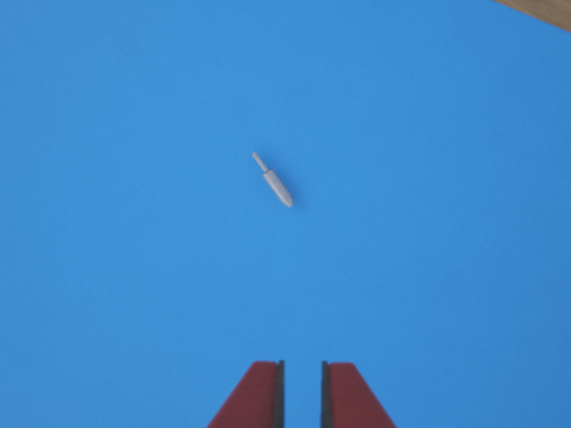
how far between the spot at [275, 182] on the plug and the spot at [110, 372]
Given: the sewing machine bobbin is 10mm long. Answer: Around 224mm
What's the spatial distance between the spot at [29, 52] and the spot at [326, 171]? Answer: Around 240mm
